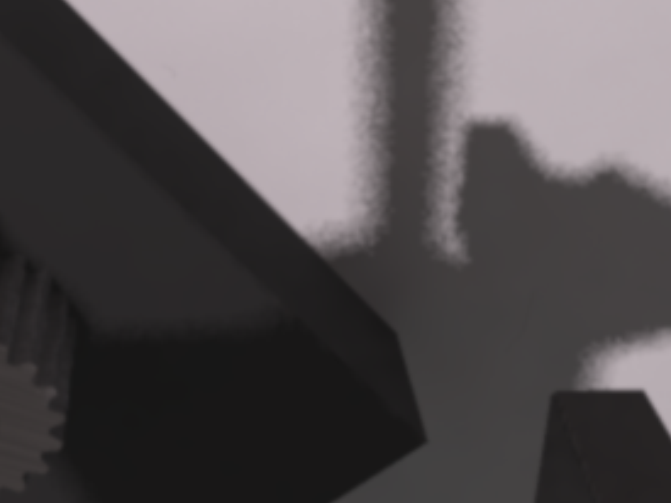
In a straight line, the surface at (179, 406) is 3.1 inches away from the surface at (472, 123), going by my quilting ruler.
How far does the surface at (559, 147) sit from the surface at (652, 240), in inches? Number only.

1.3

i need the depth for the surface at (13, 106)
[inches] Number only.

6.6

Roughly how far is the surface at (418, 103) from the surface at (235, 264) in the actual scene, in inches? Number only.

2.1

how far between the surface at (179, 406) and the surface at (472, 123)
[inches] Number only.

3.1

